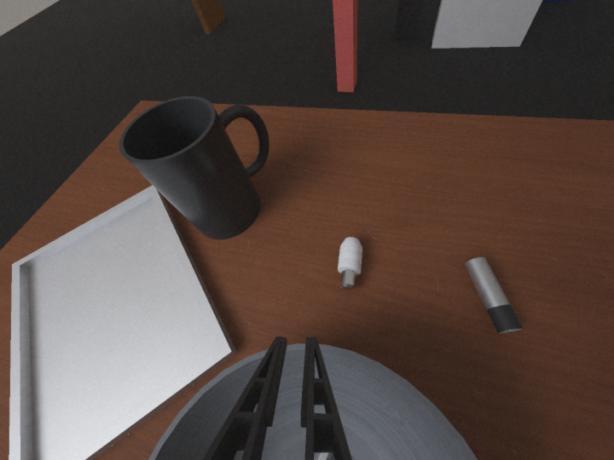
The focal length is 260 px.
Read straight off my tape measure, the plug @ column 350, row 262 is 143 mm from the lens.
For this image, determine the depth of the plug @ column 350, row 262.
That's 143 mm.
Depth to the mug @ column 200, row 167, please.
The camera is 128 mm from the mug @ column 200, row 167.
